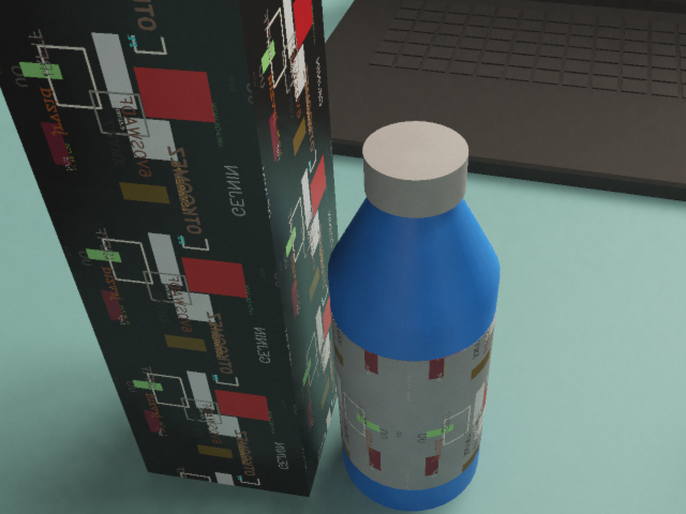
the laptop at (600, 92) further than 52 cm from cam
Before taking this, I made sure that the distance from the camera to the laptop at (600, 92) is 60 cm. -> yes
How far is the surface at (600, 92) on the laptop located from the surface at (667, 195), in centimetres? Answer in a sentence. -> Taking depth into account, the surface at (600, 92) on the laptop and the surface at (667, 195) are 12 cm apart.
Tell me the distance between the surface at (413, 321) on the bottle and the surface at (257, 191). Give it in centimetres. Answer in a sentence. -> Measured in 3D, the distance from the surface at (413, 321) on the bottle to the surface at (257, 191) is 7 cm.
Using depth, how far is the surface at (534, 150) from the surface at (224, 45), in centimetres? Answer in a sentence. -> A string stretched from the surface at (534, 150) to the surface at (224, 45) would measure 37 cm.
